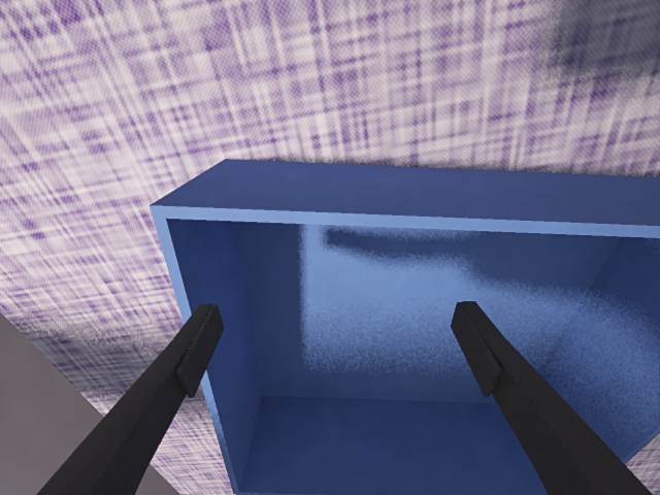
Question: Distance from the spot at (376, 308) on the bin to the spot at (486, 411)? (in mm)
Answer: 174

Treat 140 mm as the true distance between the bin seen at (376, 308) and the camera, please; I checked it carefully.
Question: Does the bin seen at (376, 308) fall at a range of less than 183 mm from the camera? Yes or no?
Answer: Yes.

